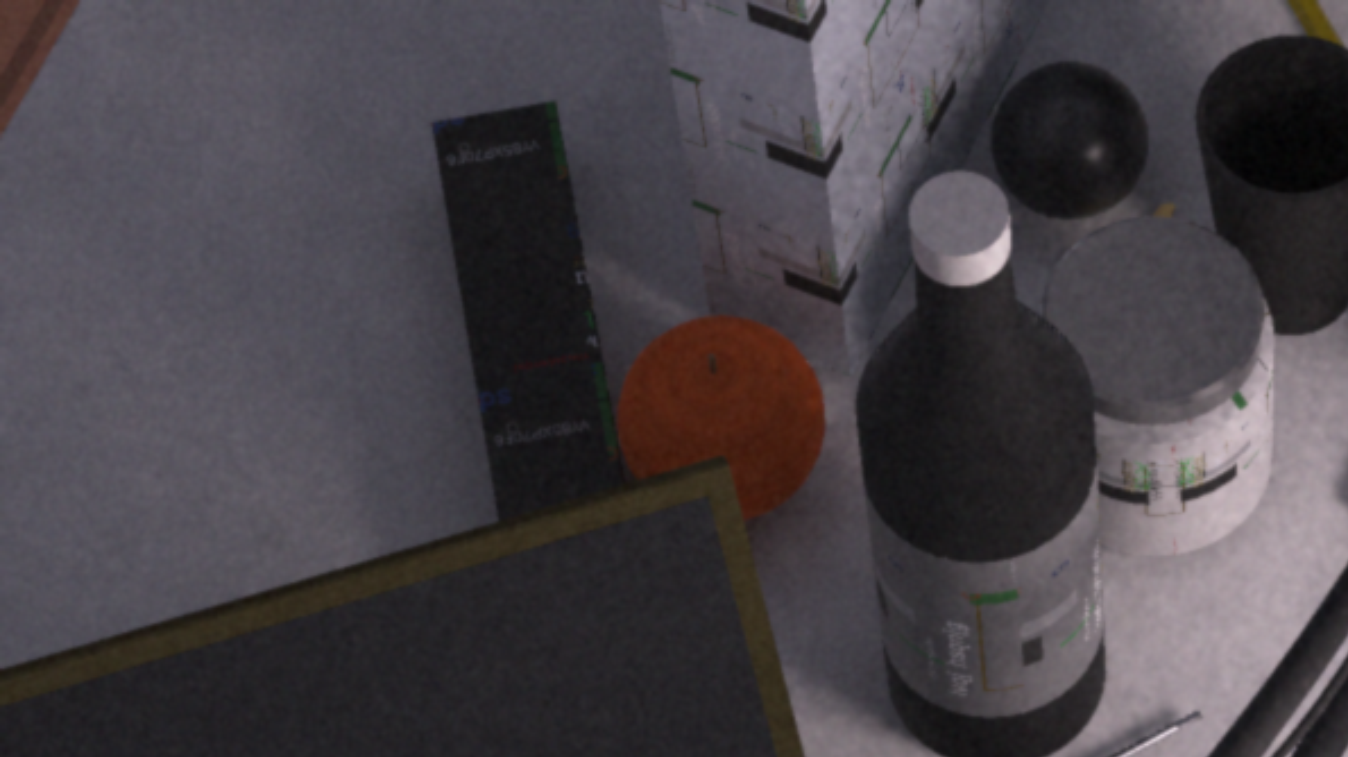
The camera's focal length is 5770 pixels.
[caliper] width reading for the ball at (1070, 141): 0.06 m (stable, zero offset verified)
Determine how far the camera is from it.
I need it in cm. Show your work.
Actual size ≈ 6.0 cm, as given
Edge pixels: (991, 140), (1147, 140)
Size in pixels = 1147 − 991 = 156 px
Distance = focal length × actual size / size in pixels = 5770 × 6.0 / 156 = 221.9 cm
